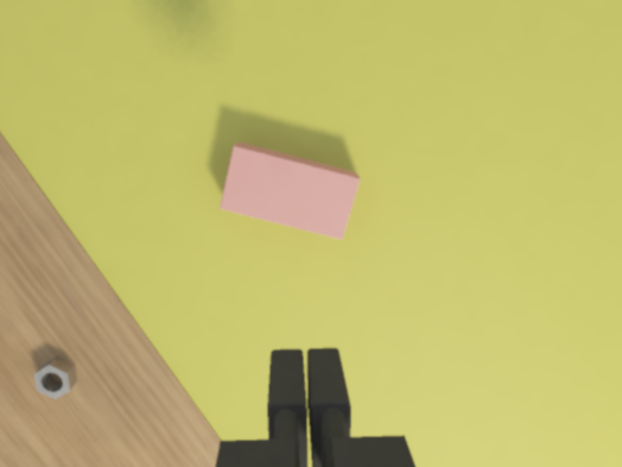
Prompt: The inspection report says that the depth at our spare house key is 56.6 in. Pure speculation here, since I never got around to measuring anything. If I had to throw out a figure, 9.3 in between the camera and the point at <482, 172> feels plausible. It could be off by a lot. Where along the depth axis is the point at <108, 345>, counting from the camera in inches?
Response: 11 in.

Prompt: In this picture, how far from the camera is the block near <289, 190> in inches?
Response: 9.4 in.

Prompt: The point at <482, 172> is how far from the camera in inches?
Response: 10.1 in.

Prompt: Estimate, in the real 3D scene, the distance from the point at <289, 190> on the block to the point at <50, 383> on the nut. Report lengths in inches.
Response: 7.3 in.

